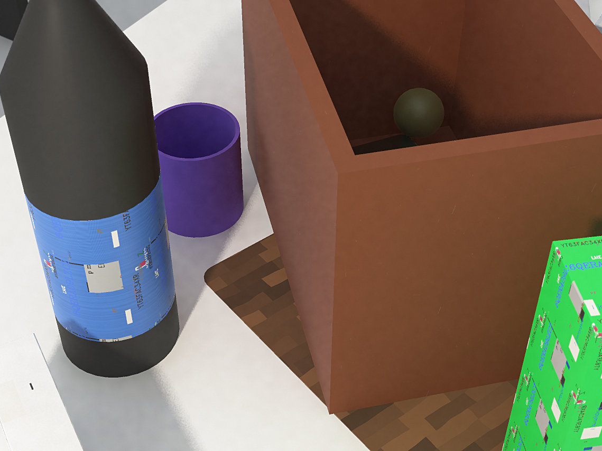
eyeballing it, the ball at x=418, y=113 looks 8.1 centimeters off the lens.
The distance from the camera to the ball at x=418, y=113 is 84 centimeters.
